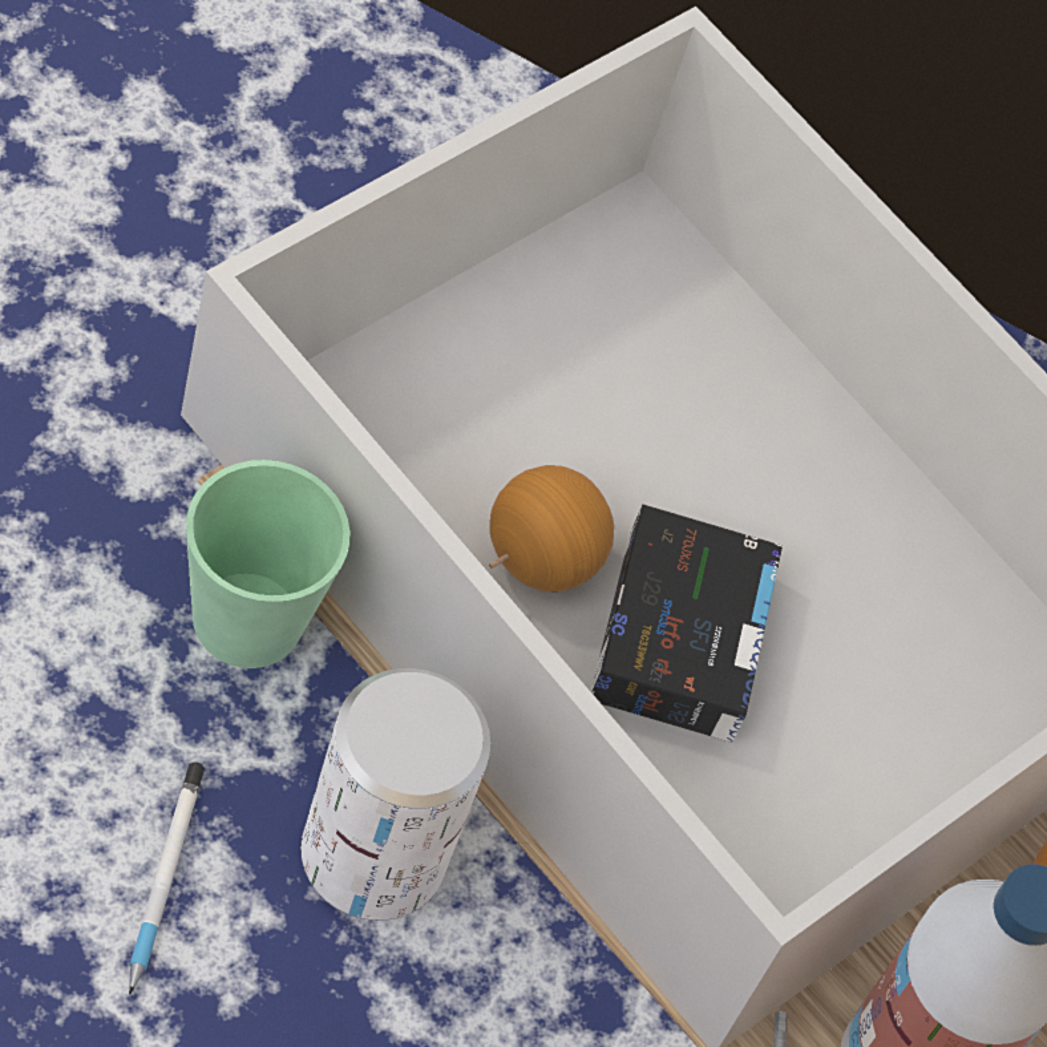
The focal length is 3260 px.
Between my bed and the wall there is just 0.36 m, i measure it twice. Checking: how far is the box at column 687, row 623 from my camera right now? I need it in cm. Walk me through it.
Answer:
Actual size ≈ 7.2 cm
Endpoints: (613, 604), (761, 642)
Size in pixels = √((761 − 613)² + (642 − 604)²) = 153 px
Distance = focal length × actual size / size in pixels = 3260 × 7.2 / 153 = 153.4 cm
